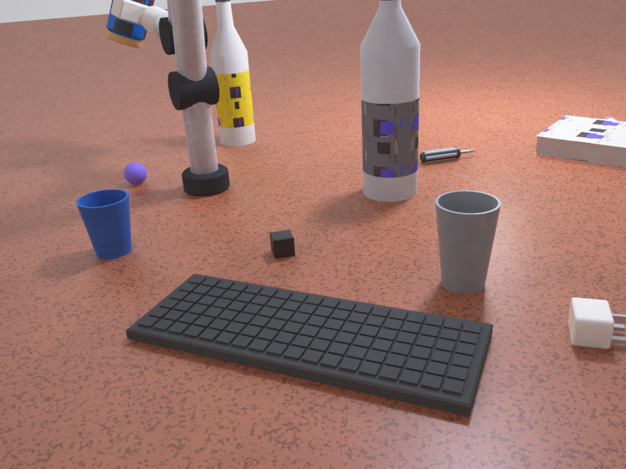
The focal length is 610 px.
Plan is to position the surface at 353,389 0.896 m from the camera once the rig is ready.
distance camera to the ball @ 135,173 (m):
1.074
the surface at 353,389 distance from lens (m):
0.551
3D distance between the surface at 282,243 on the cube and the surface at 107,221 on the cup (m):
0.232
